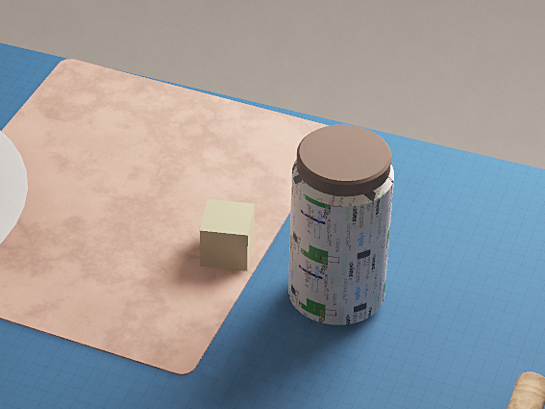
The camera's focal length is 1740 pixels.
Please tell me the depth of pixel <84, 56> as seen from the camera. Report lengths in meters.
2.98
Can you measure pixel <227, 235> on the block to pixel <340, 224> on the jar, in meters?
0.13
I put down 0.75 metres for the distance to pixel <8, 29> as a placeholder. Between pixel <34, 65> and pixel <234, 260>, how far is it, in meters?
0.34
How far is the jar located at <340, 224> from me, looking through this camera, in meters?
1.29
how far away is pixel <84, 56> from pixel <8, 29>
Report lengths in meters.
0.16
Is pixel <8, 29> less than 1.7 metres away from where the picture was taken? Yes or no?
No
